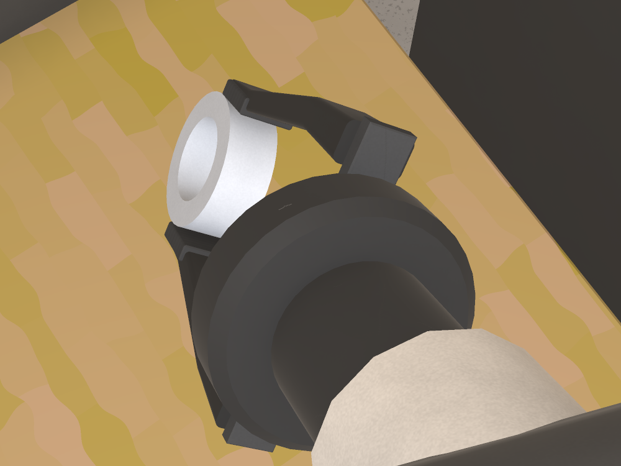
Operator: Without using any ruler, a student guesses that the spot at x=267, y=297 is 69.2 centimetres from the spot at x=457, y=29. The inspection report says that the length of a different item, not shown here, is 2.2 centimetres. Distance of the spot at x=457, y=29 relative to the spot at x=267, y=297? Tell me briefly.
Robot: approx 79.5 centimetres
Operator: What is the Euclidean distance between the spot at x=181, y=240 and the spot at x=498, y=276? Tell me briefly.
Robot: Around 29.9 centimetres.
